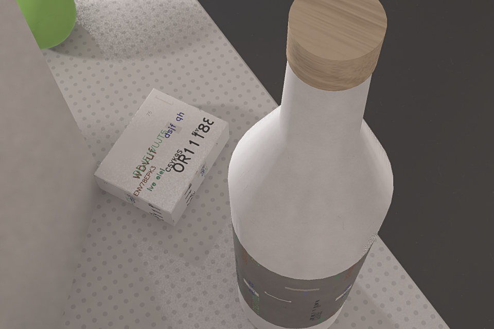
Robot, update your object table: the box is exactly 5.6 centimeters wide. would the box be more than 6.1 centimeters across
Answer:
No.
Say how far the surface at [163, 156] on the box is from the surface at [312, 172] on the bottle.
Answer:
Straight line: 19.9 centimeters.
